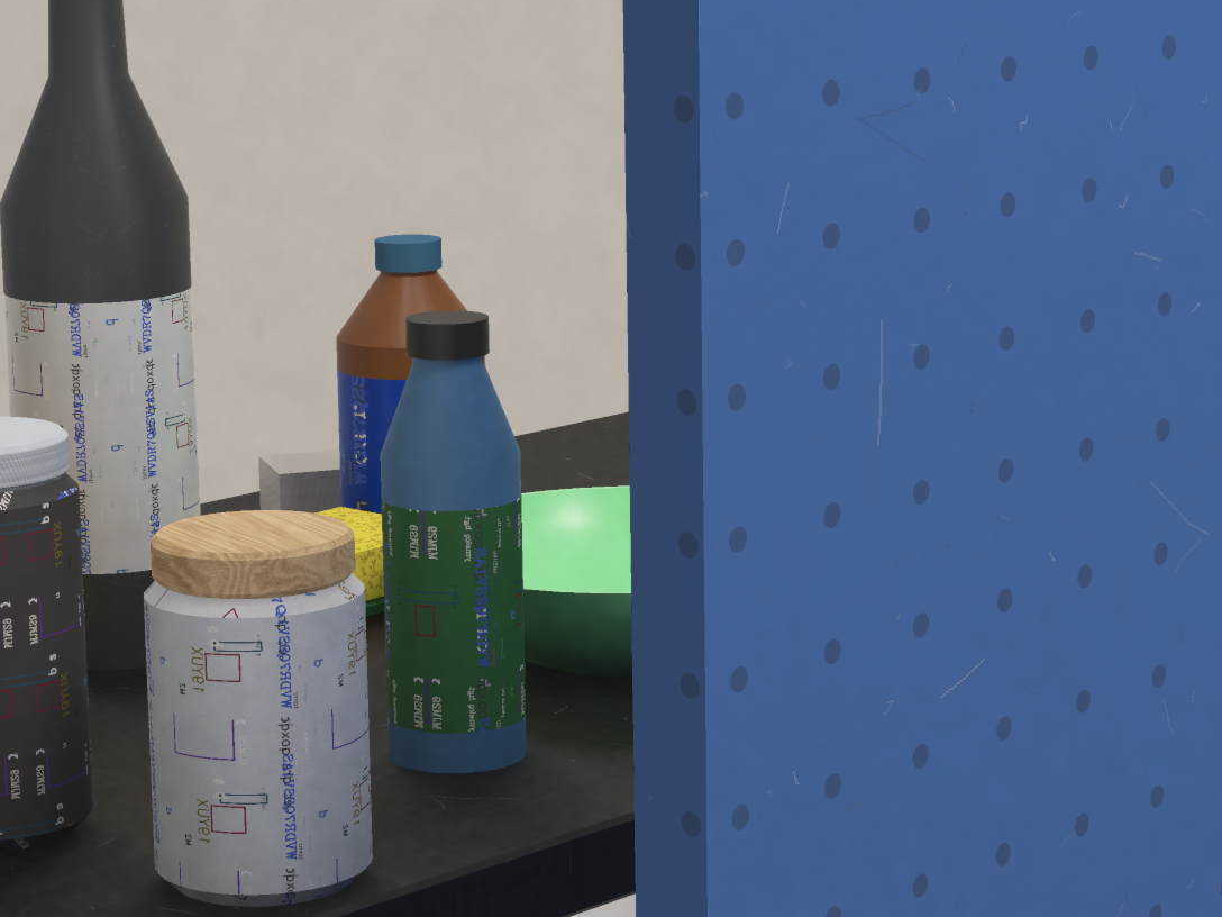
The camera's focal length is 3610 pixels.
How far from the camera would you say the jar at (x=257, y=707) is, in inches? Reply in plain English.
The camera is 45.1 inches from the jar at (x=257, y=707).
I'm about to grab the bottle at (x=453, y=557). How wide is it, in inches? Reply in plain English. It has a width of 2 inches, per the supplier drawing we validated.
2 inches wide.
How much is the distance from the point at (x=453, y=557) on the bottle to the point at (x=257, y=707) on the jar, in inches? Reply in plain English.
Straight line: 6.5 inches.
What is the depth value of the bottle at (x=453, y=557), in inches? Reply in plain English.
It's 51.8 inches away.
